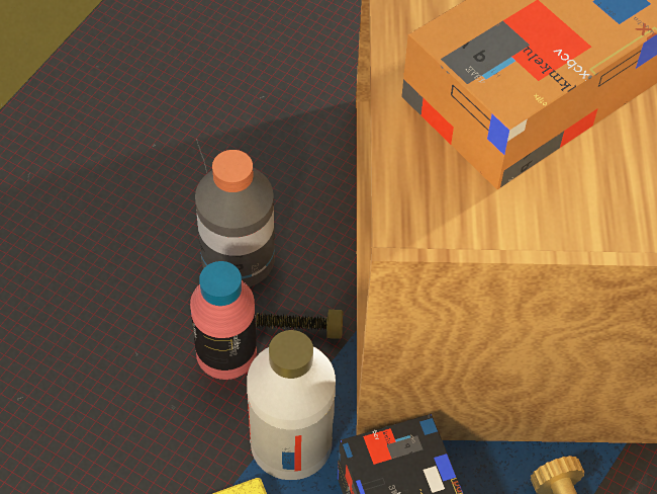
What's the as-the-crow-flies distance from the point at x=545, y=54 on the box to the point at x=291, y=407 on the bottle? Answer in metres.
0.293
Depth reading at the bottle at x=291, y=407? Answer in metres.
0.961
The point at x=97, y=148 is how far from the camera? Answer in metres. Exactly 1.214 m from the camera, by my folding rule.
1.214
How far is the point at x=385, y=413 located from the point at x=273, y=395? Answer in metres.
0.11
